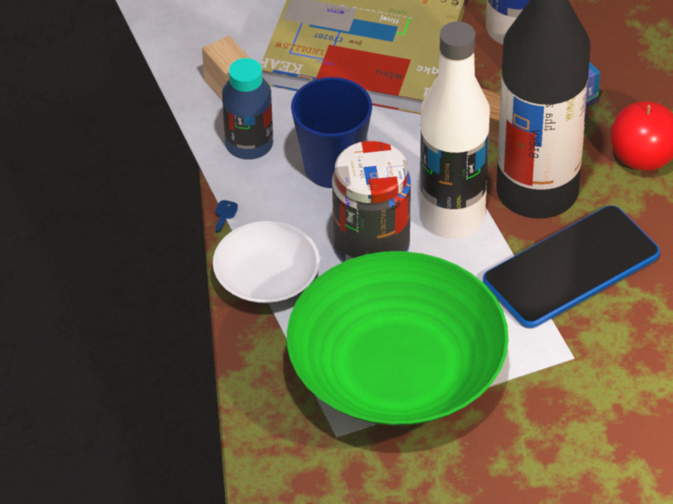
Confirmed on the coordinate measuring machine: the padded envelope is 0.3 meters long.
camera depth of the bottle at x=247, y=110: 2.5 meters
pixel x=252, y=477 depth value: 2.4 meters
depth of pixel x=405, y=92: 2.6 meters
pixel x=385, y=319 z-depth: 2.5 meters
